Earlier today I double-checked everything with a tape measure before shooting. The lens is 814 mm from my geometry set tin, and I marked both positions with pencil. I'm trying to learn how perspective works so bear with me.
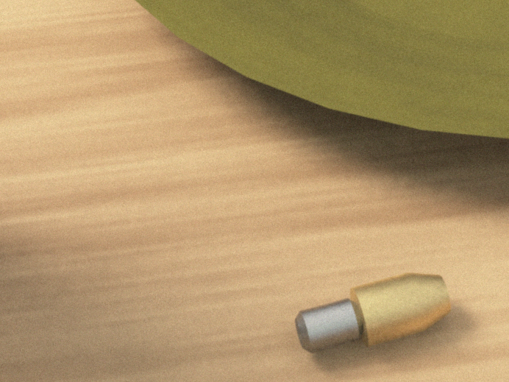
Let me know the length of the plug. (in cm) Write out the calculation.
Distance ≈ 30.3 cm
Opposite edges: (298, 334), (448, 292)
Size in pixels = √((448 − 298)² + (334 − 292)²) = 156 px
Focal length ≈ 1370 px
Real size = distance × size in pixels / focal length = 30.3 × 156 / 1370 = 3.5 cm
